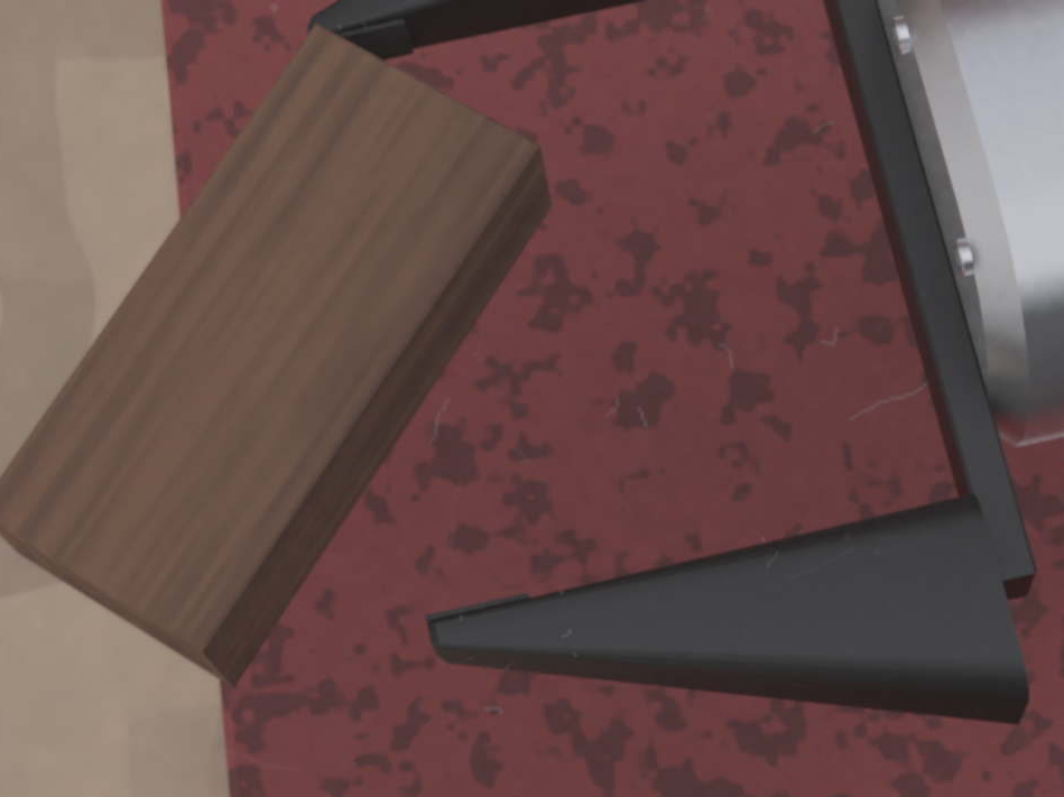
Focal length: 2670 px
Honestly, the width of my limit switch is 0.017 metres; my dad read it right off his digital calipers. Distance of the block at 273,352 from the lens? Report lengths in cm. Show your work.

True span ≈ 4.4 cm
Edge pixels: (149, 263), (403, 431)
Span in the image = √((403 − 149)² + (431 − 263)²) = 305 px
Distance from the camera = focal length × true span ÷ span in the image = 2670 × 4.4 ÷ 305 = 38.5 cm
